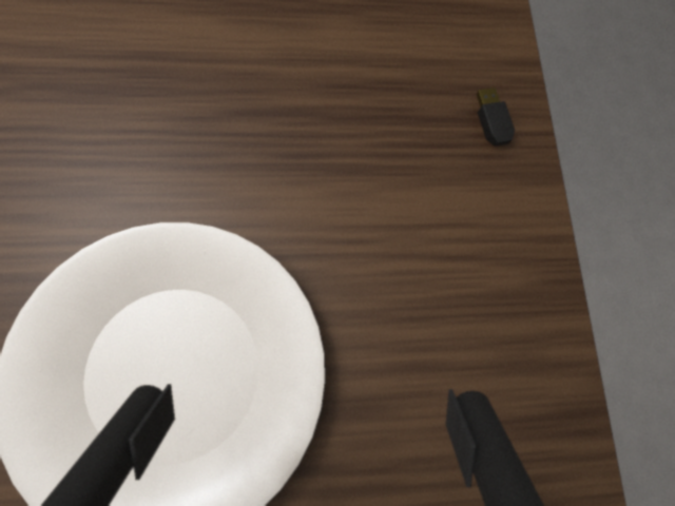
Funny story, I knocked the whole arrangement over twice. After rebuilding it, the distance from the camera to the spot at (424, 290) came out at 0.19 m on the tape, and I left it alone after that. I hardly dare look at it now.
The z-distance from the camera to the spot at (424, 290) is 0.19 m.
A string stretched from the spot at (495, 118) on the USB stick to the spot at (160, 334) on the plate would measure 0.18 m.
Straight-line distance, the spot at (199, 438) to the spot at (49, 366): 0.06 m.
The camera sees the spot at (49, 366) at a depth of 0.16 m.
